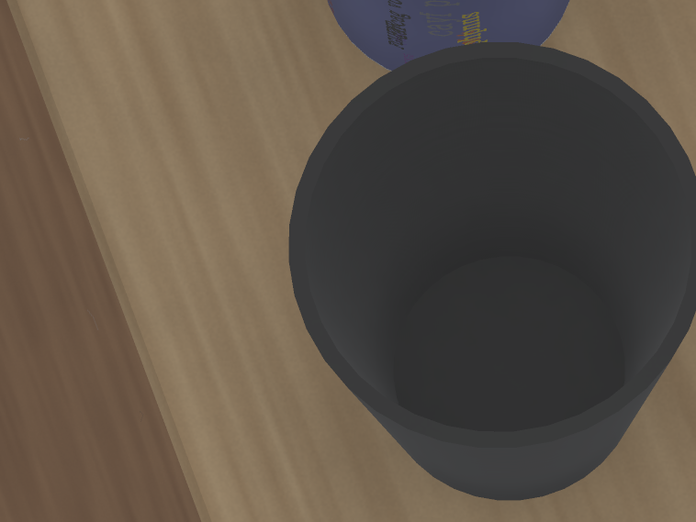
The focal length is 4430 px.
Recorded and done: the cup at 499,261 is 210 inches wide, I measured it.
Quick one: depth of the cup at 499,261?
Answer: 35.7 inches.
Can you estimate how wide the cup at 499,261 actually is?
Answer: About 3 inches, going by the photo. Is 210 inches a typo?
